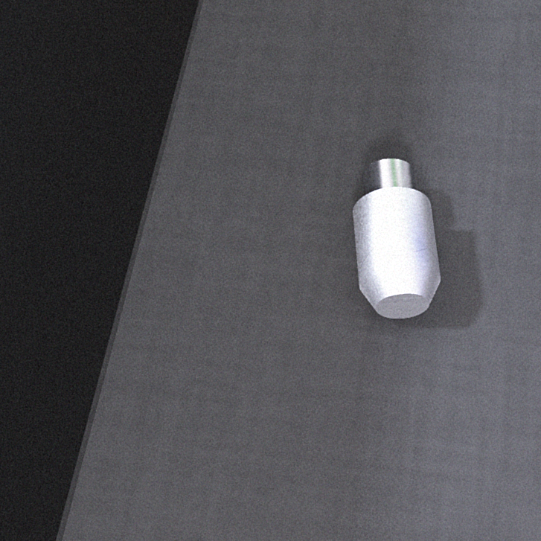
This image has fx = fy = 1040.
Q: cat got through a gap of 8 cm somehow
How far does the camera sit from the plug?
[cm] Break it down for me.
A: True size ~ 4.5 cm
Edge pixels: (389, 157), (402, 317)
Apparent size = sqrt((402 - 389)**2 + (317 - 157)**2) = 161 px
Distance = focal length * true size / apparent size = 1040 * 4.5 / 161 = 29.1 cm
